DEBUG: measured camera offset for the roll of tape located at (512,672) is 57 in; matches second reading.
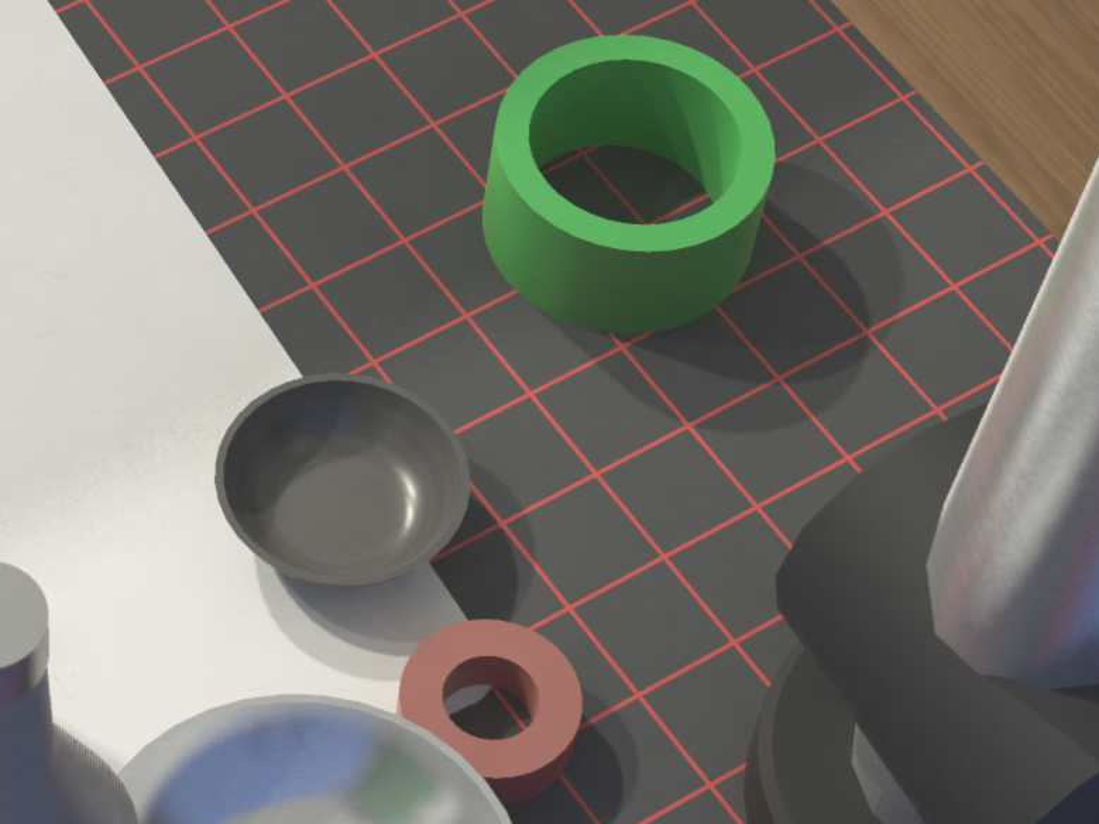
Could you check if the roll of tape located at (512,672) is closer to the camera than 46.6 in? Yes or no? No
